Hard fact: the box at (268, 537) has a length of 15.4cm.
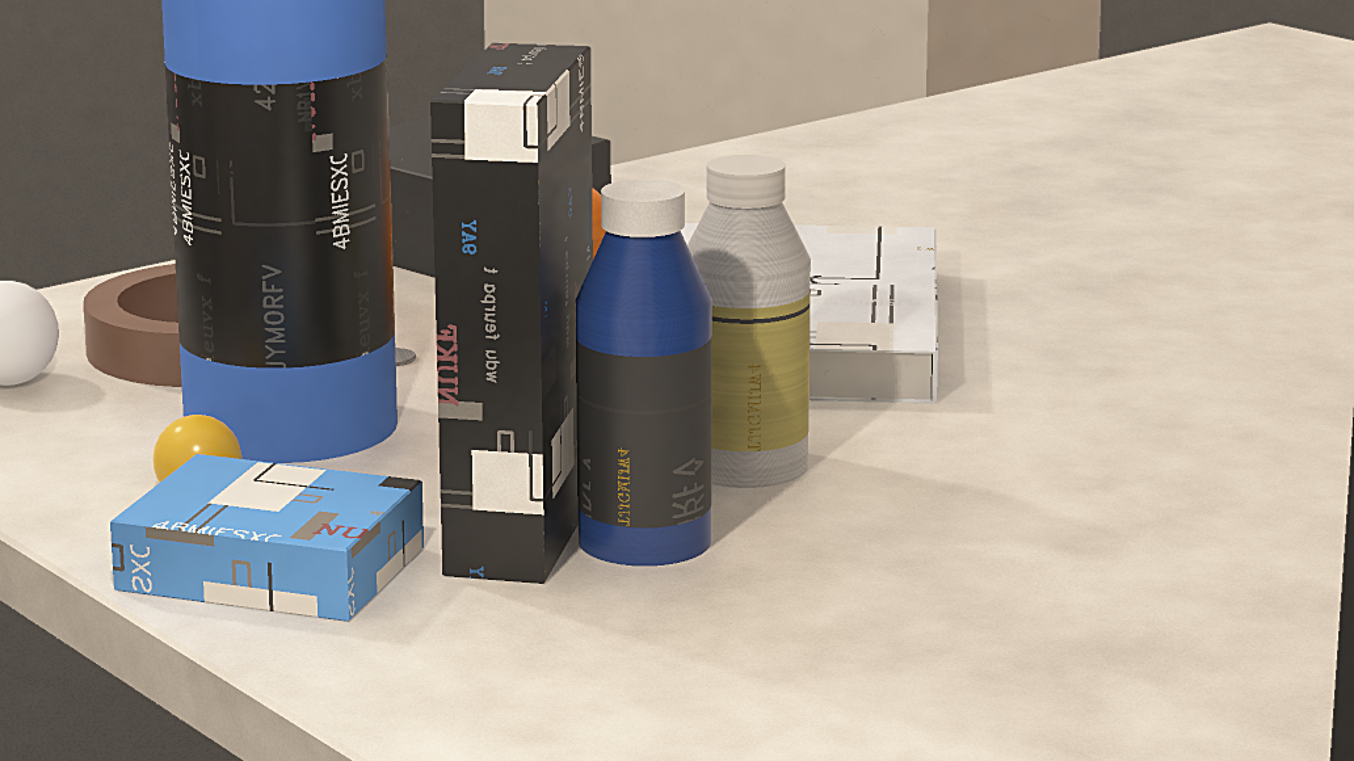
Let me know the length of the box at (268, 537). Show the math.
Real size: about 15.4 cm (your figure)
So the length is 15.4 cm.
